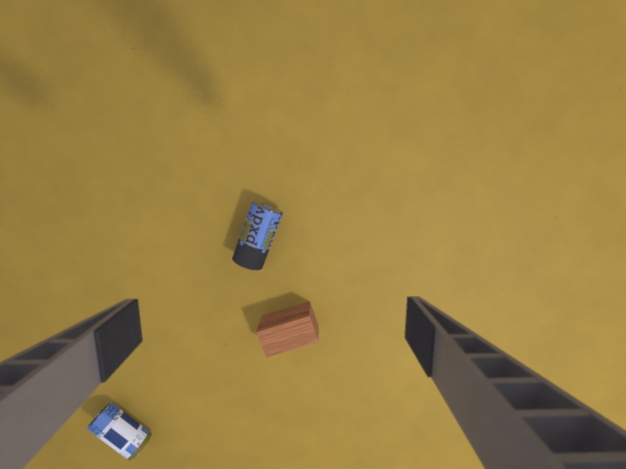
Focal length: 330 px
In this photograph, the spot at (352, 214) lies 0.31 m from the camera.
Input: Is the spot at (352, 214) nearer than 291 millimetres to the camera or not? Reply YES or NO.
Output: NO
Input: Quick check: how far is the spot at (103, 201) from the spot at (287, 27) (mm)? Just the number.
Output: 225
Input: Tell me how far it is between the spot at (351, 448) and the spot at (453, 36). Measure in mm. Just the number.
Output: 417
